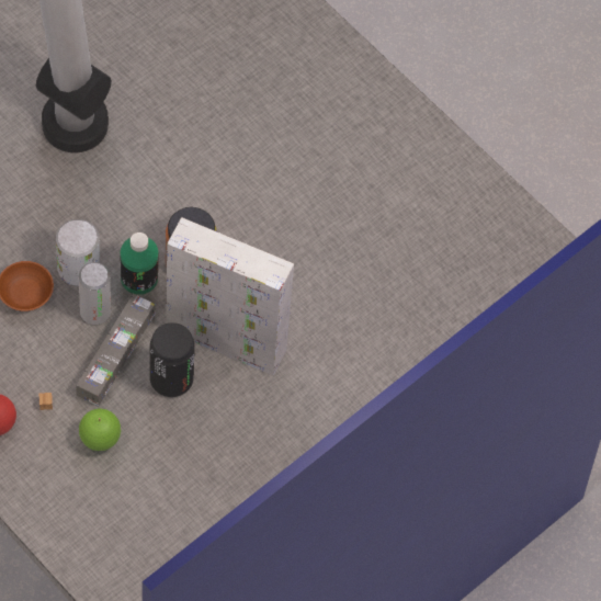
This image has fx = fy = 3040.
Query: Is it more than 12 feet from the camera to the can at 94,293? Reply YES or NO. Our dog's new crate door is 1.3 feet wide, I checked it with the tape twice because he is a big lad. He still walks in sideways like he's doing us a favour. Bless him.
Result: YES
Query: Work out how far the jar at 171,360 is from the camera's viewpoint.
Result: around 16 feet
